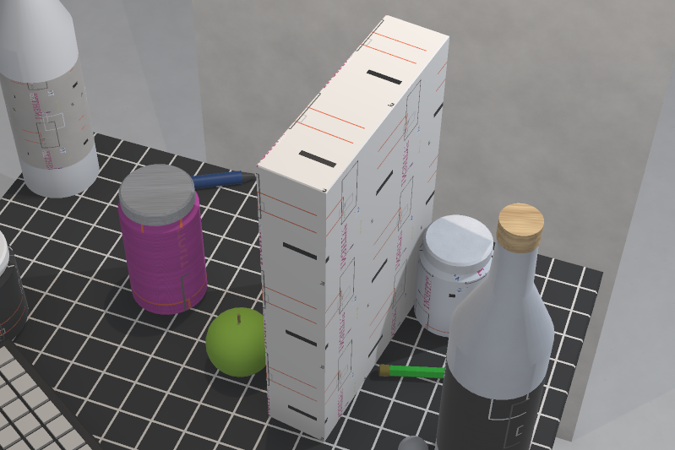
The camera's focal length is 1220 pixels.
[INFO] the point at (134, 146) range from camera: 1284 mm
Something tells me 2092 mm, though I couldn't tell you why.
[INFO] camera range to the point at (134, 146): 1284 mm
